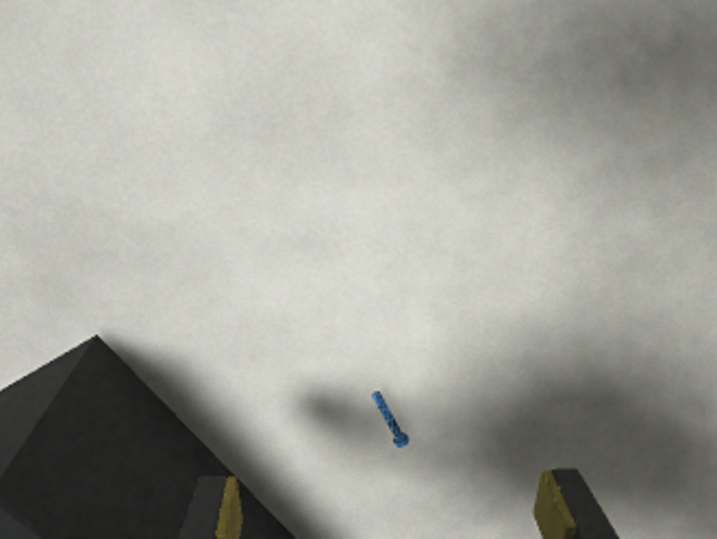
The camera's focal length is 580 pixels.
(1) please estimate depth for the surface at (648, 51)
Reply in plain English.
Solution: Roughly 14 centimetres from the viewpoint.
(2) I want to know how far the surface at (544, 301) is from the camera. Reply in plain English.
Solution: Its depth is about 17 centimetres.
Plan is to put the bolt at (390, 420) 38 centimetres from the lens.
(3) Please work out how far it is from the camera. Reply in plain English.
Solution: 19 centimetres, roughly.
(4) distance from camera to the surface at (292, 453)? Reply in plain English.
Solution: Approximately 20 centimetres.
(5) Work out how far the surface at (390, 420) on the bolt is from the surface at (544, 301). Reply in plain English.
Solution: Approximately 6 centimetres.
